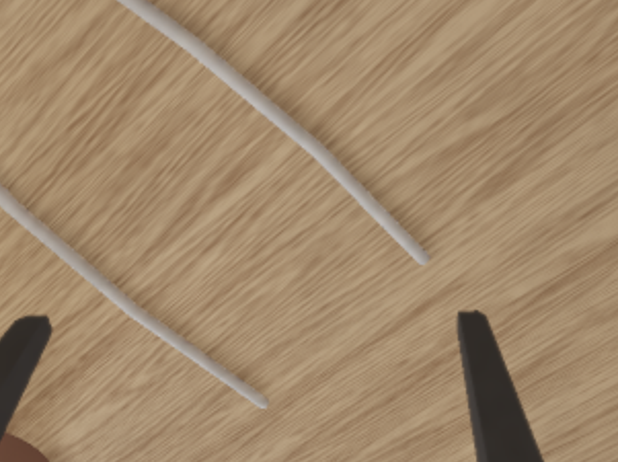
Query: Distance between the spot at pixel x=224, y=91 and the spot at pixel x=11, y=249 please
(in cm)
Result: 13 cm
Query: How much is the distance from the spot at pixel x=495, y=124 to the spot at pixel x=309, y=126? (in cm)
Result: 7.8 cm
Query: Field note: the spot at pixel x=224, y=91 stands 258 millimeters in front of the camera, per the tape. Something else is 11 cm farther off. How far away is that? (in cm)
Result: 36.8 cm
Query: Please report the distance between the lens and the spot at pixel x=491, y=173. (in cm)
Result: 27.8 cm
